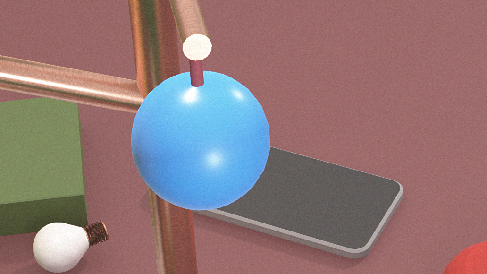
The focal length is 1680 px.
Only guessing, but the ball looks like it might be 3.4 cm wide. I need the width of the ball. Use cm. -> 3.9
